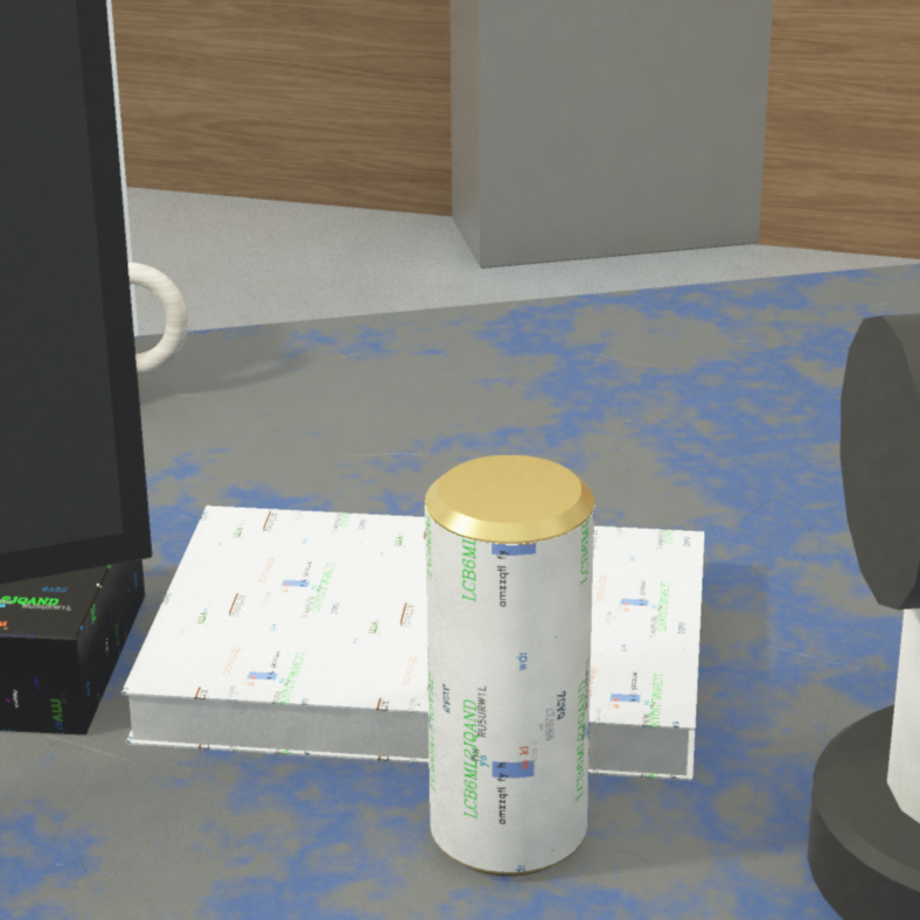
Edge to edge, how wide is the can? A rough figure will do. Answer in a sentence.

That'd be about 5 centimeters.

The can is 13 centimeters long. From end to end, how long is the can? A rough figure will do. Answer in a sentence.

It's 13 centimeters long.

